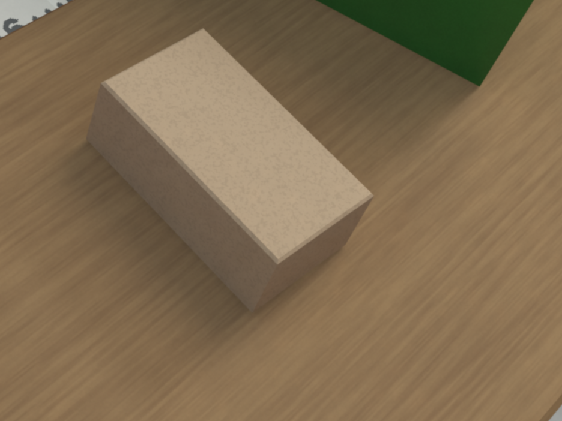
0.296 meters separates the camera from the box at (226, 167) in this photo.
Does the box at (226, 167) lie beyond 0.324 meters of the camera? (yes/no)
no
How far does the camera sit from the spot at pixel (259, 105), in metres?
0.309
